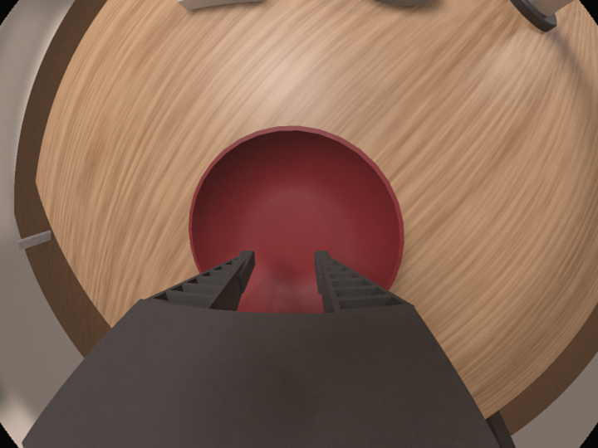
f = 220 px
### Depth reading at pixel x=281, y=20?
Around 13.8 centimetres.

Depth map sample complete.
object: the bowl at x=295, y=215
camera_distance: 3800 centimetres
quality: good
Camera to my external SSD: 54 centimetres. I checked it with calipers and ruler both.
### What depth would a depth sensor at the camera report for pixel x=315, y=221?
Around 16.7 centimetres.

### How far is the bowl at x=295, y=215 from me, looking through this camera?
Roughly 16.8 centimetres. The 3800 centimetres figure must have the wrong number or unit.

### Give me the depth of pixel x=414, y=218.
Around 15.7 centimetres.

